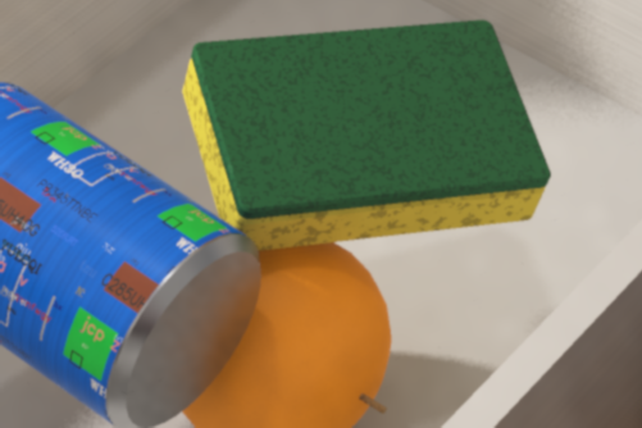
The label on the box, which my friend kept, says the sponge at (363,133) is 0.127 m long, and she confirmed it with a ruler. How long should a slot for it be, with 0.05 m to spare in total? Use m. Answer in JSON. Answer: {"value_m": 0.177}
